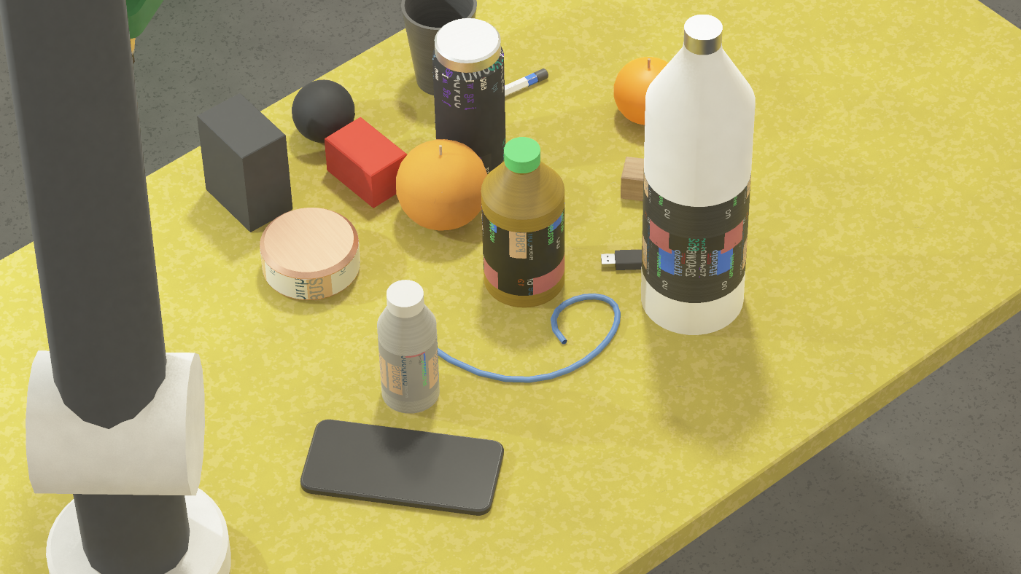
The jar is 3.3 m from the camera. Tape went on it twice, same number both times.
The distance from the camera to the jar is 3.3 m.
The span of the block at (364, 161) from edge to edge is 0.1 m.
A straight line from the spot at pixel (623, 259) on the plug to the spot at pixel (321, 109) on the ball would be 0.4 m long.
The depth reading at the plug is 3.3 m.
